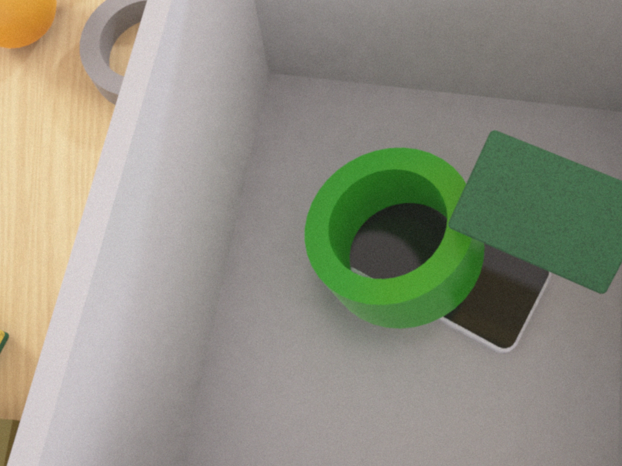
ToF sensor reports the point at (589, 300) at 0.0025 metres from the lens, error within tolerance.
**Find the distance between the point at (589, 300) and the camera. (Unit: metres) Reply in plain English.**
I think there's been a mix-up: it looks like 0.465 metres, not 0.0025 metres.

